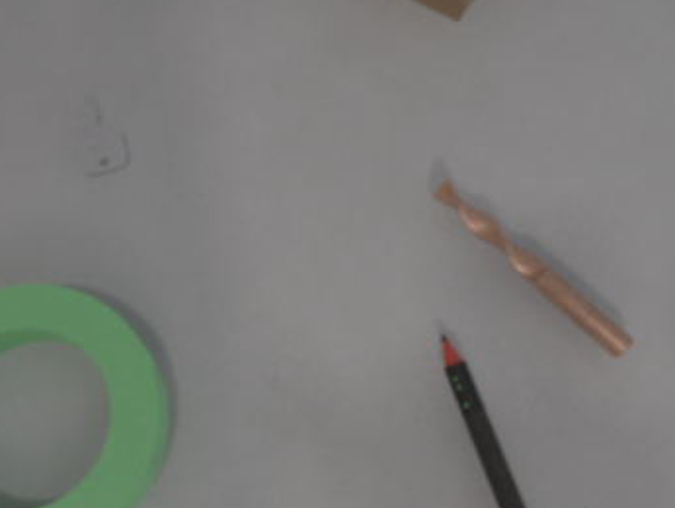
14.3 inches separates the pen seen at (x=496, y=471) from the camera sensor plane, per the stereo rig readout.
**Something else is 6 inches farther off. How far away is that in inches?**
20.3 inches

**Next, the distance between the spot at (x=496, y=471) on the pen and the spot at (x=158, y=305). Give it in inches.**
roughly 6.7 inches

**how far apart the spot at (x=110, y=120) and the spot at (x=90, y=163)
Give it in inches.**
roughly 1.1 inches

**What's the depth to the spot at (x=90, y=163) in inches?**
roughly 16.3 inches

